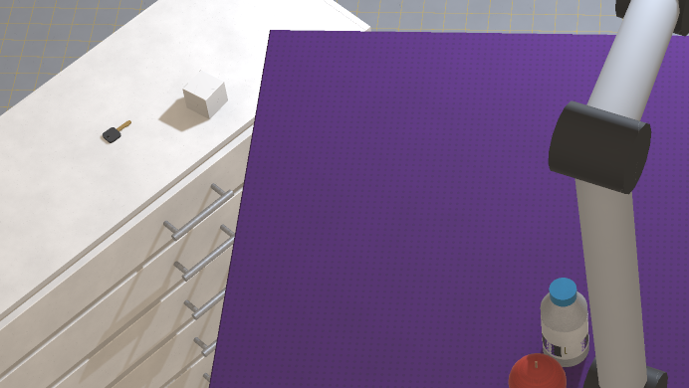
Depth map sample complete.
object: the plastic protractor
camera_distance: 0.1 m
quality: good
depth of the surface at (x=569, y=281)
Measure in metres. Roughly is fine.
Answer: Close to 2.6 m.
